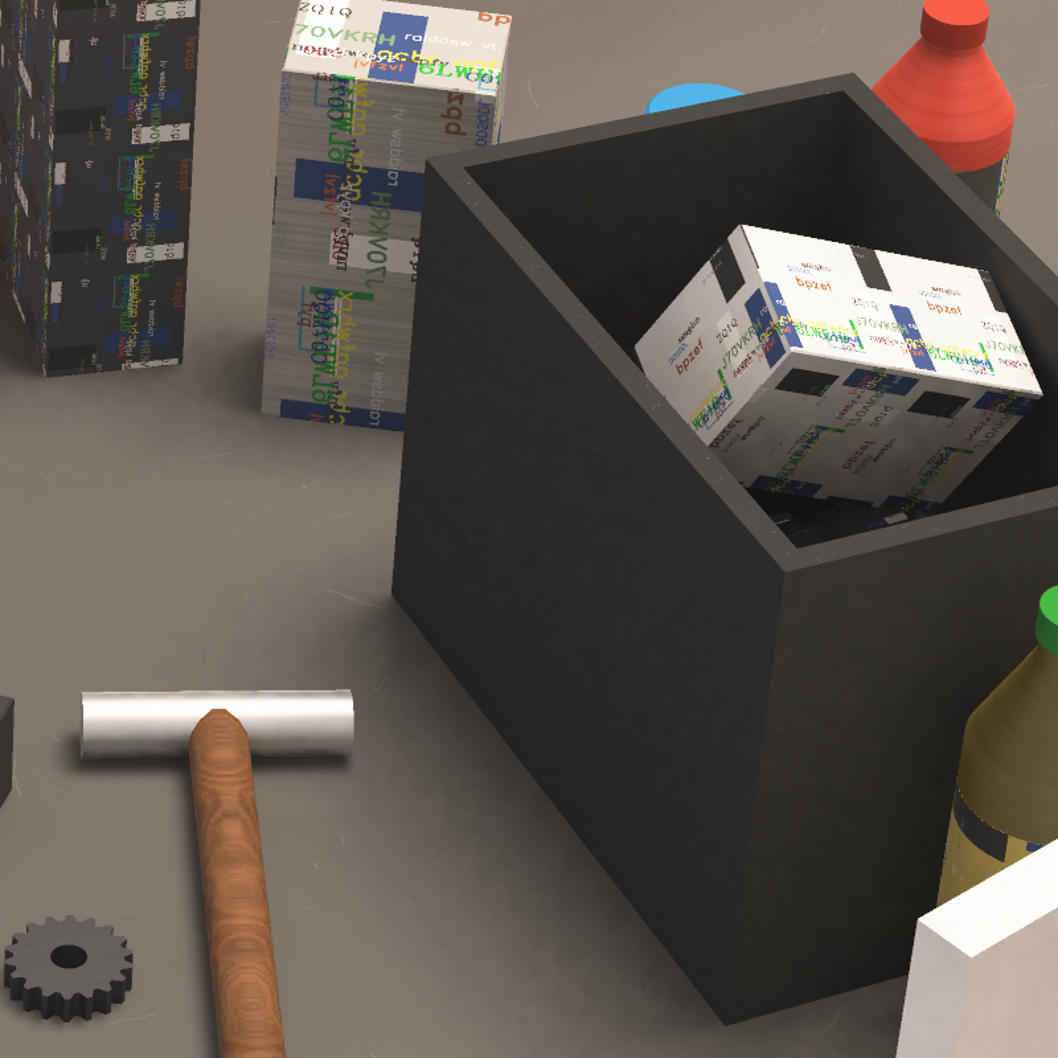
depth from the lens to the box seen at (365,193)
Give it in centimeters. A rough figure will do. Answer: The camera is 233 cm from the box seen at (365,193).
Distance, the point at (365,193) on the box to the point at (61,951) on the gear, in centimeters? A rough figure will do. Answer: Around 41 cm, point to point.
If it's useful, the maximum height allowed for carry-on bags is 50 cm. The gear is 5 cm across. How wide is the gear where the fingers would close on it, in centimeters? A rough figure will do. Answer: The stated value is 5 cm.
